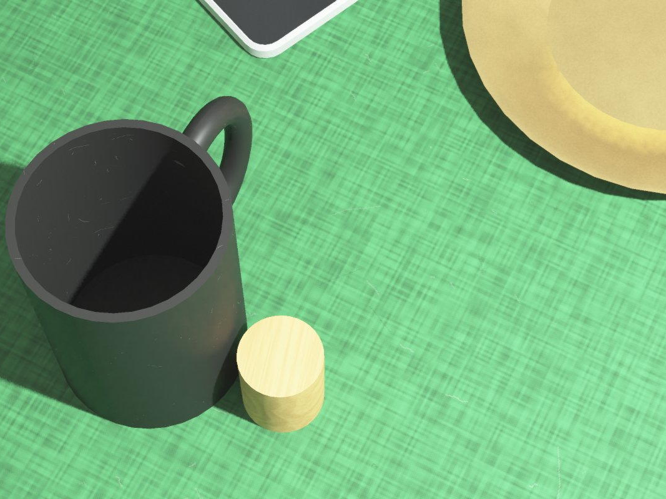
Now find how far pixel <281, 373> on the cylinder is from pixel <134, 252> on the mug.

8.7 cm

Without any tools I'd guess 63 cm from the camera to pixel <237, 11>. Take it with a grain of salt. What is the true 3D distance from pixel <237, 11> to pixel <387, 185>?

9.6 cm

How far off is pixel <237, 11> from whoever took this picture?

60.1 cm

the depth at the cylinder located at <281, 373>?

50.4 cm

